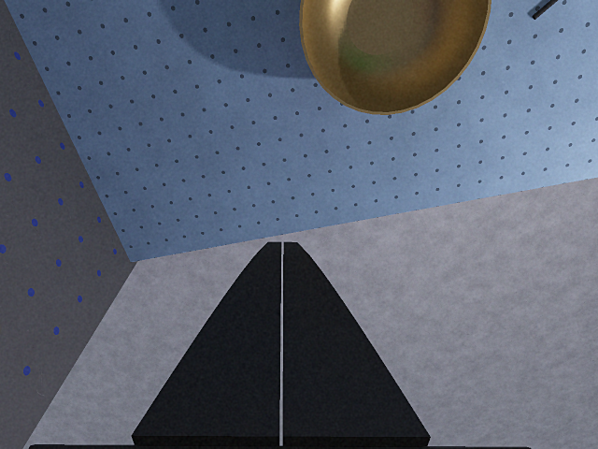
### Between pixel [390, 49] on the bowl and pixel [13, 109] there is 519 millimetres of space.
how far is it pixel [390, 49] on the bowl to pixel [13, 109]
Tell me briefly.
519 millimetres

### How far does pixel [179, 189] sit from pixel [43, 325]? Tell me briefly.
283 millimetres

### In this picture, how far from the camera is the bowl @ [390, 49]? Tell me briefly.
550 millimetres.

